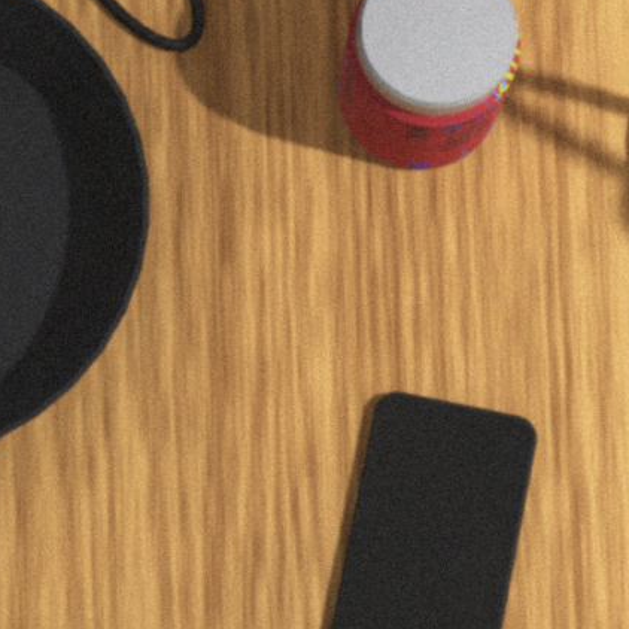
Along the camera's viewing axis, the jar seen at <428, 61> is 112.1 centimeters out.
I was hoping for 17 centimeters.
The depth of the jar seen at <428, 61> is 112.1 centimeters.
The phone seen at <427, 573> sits 116.8 centimeters from the camera.
